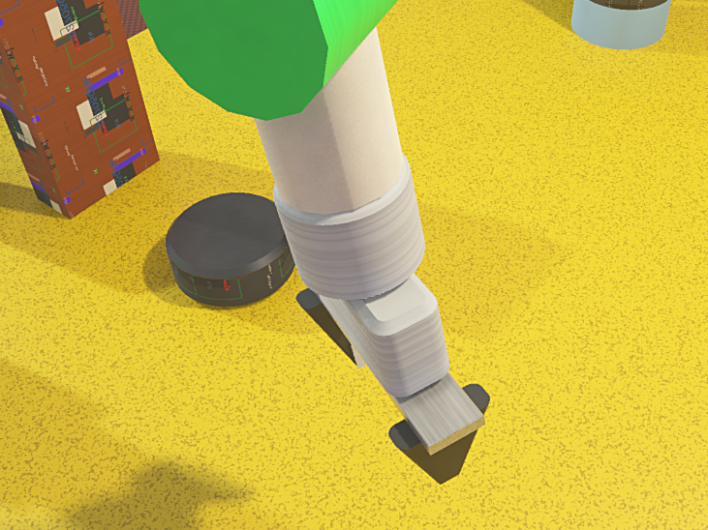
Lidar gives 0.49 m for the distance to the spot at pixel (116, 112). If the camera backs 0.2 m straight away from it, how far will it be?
0.69 m
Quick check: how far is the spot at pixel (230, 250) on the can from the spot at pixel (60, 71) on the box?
0.13 m
